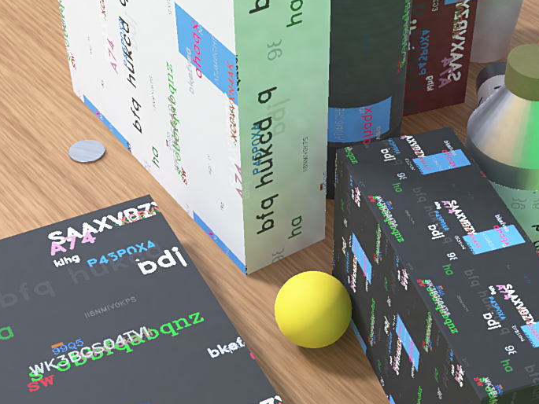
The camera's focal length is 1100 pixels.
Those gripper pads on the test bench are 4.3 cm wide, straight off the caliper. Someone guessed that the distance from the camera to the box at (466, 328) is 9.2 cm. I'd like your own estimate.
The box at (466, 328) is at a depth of 45.9 cm.
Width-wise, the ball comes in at 3.9 cm.
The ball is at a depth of 54.8 cm.
